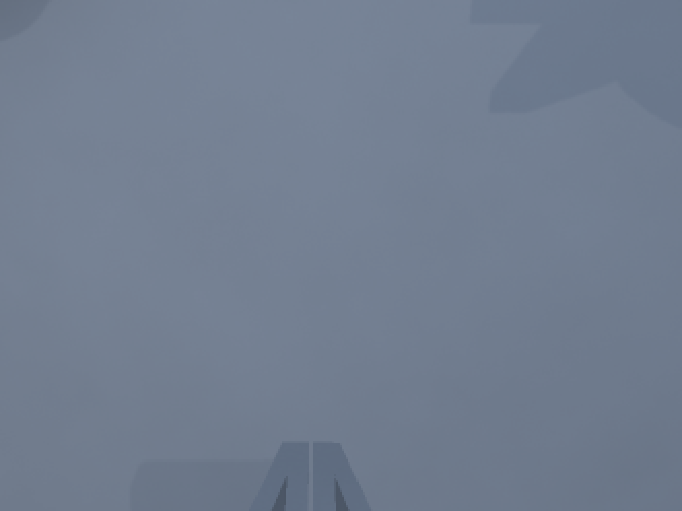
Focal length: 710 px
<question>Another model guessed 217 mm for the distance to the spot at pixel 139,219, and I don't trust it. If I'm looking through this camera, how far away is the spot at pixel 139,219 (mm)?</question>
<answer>232 mm</answer>
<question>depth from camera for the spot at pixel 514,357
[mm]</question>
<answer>253 mm</answer>
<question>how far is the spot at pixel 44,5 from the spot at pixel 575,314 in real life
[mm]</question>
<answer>195 mm</answer>
